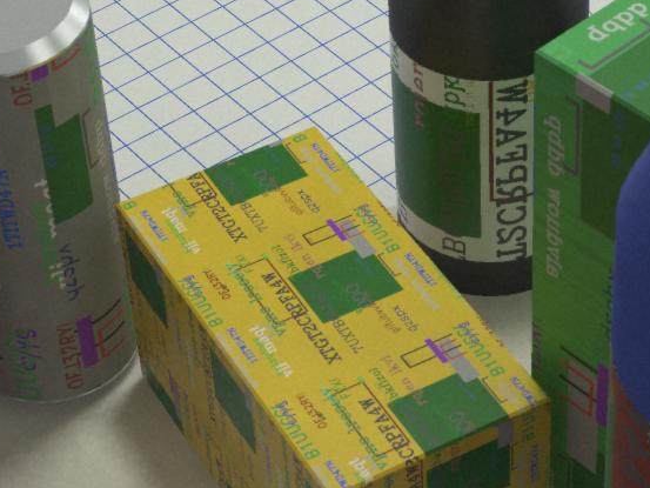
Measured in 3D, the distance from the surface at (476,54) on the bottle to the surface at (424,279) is 7.2 centimeters.
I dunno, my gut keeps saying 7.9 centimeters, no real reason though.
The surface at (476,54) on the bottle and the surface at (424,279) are 7.2 centimeters apart.
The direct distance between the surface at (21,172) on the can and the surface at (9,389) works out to 8.9 centimeters.
